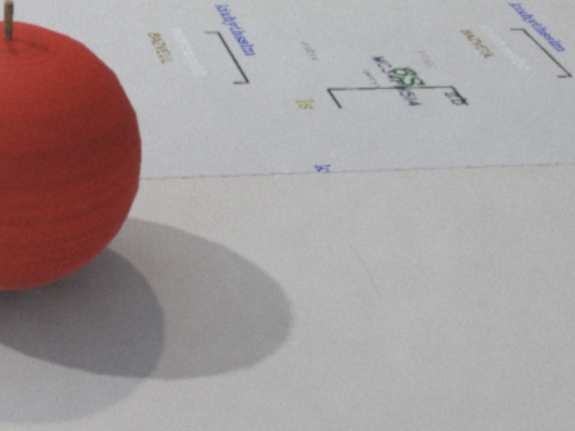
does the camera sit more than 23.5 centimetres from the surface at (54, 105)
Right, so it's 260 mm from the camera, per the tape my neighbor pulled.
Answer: Yes.
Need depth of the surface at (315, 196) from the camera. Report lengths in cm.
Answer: Depth: 33.8 centimetres.
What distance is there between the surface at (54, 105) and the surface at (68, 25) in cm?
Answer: 14.7 centimetres
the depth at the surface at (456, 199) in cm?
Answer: 34.5 centimetres.
